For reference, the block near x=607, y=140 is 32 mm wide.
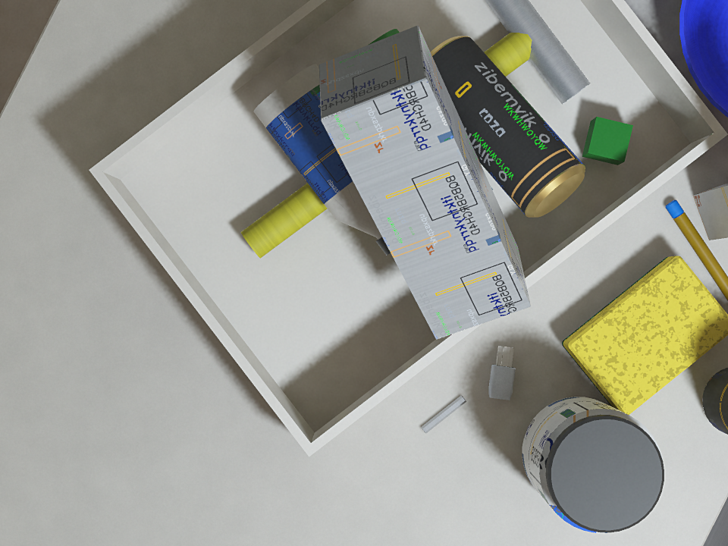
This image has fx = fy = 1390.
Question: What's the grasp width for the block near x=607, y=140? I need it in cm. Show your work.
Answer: Real span ≈ 3.2 cm, as given
So the width is 3.2 cm.
